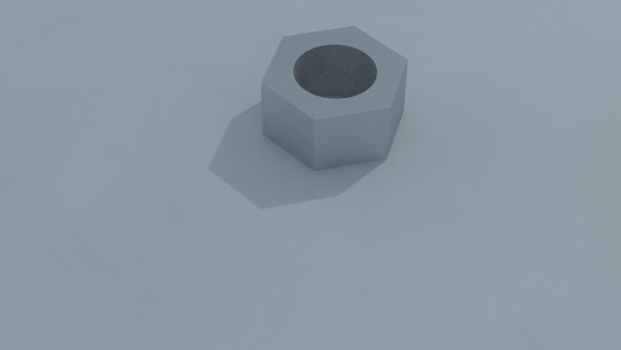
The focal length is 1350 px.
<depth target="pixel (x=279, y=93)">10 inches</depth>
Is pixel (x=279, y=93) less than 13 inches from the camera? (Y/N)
Y
